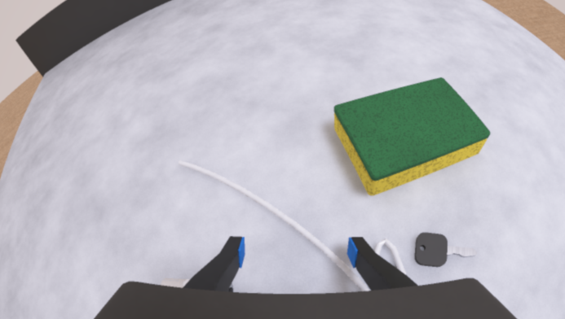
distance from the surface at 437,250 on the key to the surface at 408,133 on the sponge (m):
0.085
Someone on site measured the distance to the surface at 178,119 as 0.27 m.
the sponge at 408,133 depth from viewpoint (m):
0.18
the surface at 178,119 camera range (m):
0.27
